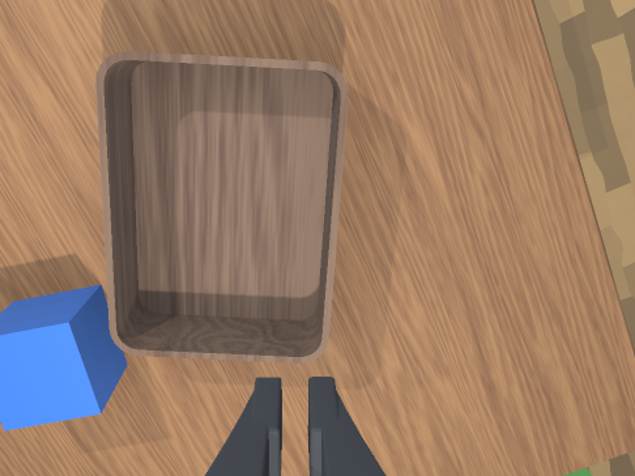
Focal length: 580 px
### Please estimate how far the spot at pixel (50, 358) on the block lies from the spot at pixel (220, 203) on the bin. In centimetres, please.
approximately 13.1 centimetres

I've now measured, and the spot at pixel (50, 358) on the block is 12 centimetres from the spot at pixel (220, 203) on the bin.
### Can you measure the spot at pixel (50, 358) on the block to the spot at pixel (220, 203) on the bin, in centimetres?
12 centimetres

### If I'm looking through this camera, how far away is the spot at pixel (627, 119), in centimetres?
approximately 113 centimetres

